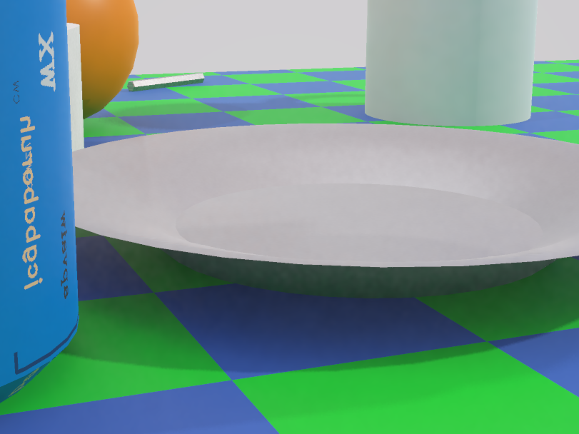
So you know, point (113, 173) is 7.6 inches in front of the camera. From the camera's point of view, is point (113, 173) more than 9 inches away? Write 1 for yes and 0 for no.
0
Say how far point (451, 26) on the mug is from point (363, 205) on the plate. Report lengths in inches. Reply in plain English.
A straight line from point (451, 26) on the mug to point (363, 205) on the plate would be 4.9 inches long.
